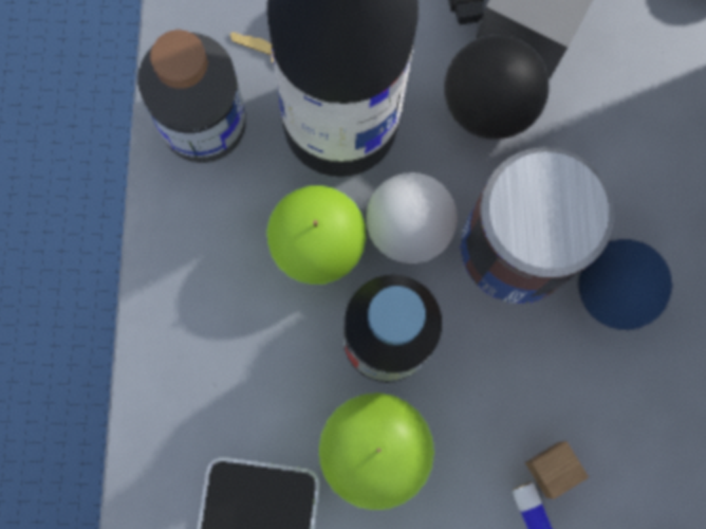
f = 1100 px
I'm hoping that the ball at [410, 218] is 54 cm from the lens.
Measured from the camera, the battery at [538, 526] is 67.2 cm away.
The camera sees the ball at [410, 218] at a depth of 66.1 cm.
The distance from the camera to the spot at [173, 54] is 60.9 cm.
